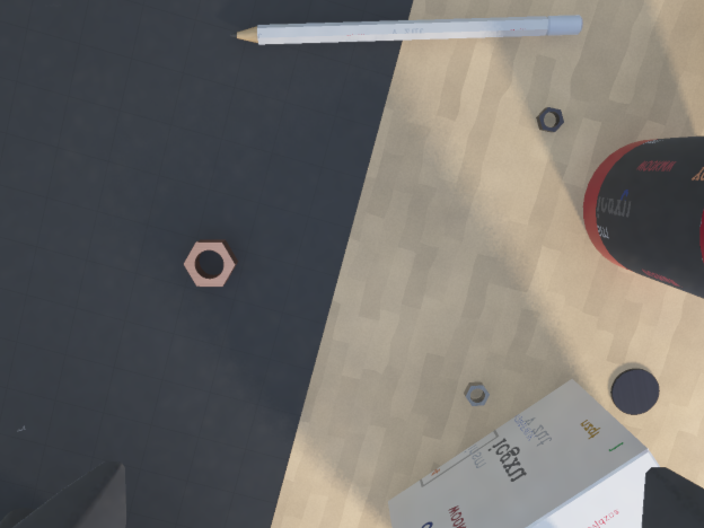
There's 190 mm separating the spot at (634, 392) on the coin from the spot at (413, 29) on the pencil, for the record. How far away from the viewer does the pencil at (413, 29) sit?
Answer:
277 mm
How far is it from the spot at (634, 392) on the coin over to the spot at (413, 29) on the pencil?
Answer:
190 mm
